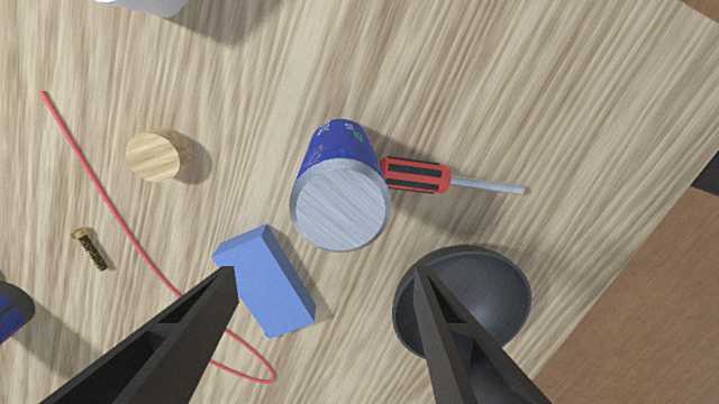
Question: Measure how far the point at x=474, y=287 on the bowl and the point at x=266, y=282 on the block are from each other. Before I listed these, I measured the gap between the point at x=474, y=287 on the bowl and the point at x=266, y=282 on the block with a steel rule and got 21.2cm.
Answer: It's 21.2cm.

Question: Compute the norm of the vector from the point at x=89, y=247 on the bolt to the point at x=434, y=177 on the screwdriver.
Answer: Straight line: 31.7cm.

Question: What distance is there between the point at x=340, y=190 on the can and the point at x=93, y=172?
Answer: 25.3cm

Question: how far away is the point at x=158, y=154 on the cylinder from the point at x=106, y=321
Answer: I get 21.4cm.

